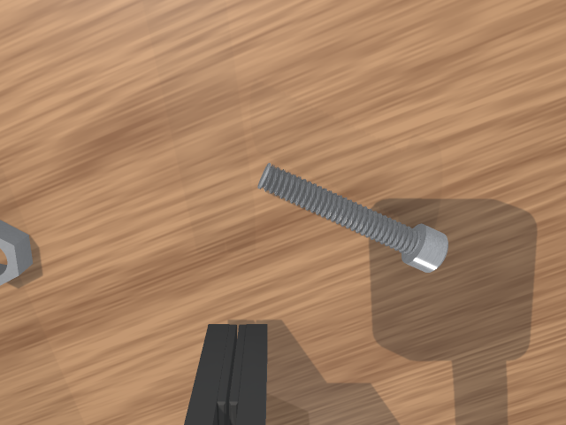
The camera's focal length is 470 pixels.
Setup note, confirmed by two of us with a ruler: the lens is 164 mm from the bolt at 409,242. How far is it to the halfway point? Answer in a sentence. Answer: It works out to 82 mm.
